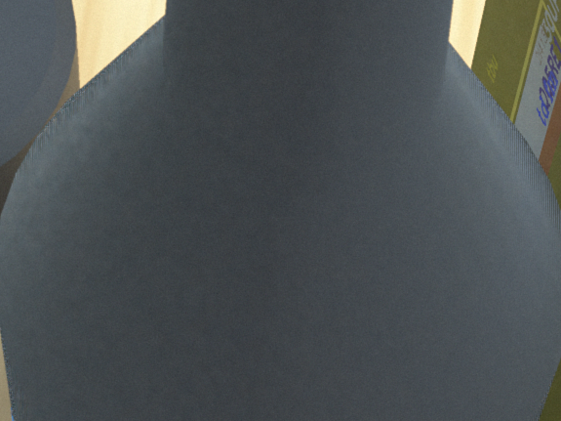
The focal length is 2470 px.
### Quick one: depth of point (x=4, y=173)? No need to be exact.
51cm.

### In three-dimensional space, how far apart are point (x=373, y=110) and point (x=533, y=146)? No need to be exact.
13cm.

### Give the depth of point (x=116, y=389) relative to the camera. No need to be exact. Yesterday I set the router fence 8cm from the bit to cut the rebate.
30cm.

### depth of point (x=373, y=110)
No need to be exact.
26cm.

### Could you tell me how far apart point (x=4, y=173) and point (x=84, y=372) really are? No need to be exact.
21cm.

